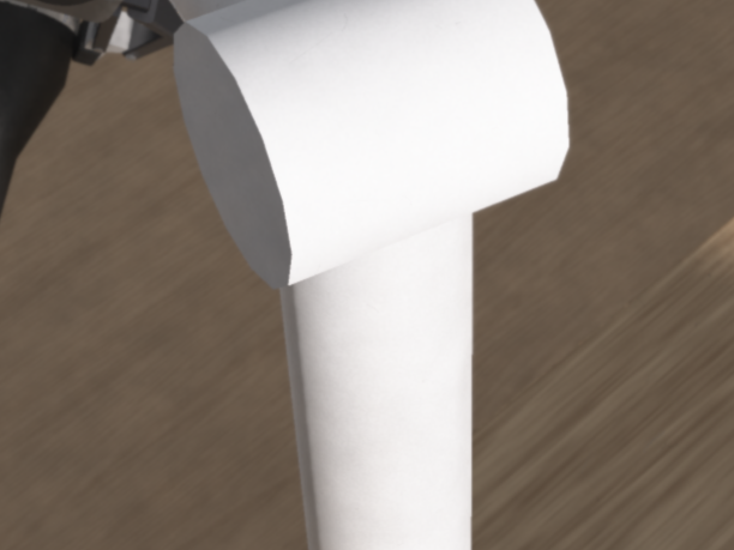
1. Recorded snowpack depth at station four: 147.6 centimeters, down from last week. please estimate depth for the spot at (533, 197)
About 192.7 centimeters from the camera.
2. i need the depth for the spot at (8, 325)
Its depth is about 182.2 centimeters.
